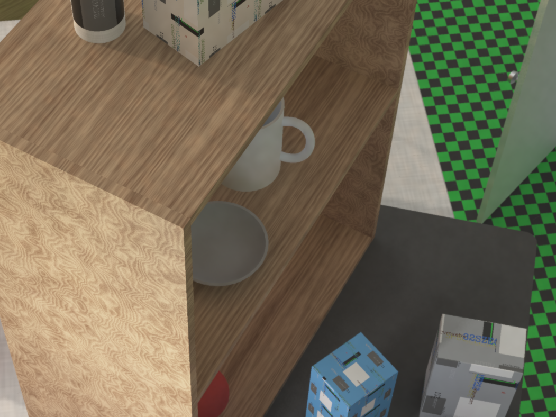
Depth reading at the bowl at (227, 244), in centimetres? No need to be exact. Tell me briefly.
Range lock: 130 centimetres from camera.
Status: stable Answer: 130 centimetres, going by the figure you gave.
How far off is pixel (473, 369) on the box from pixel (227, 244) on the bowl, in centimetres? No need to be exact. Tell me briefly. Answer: 33 centimetres
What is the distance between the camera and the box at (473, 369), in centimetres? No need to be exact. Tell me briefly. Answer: Depth: 142 centimetres.
